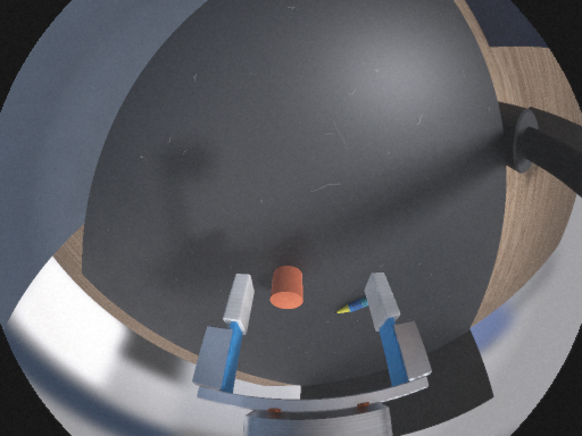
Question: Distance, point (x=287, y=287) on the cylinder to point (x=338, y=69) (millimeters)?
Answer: It's about 206 mm.

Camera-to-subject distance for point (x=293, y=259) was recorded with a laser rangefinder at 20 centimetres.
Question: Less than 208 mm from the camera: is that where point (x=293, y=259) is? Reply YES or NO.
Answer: YES

